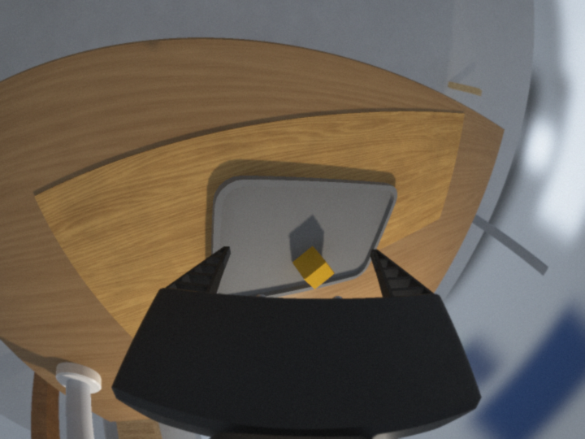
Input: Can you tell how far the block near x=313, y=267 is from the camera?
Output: 28.6 centimeters
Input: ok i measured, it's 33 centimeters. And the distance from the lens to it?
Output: 33 centimeters
